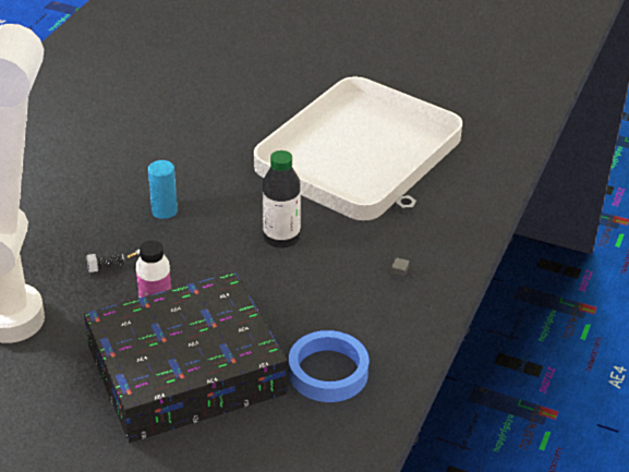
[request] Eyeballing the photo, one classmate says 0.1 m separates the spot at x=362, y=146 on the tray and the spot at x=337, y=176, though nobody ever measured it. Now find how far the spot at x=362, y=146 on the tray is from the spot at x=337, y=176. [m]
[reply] roughly 0.08 m
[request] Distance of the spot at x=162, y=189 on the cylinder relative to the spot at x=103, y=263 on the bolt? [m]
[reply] roughly 0.14 m
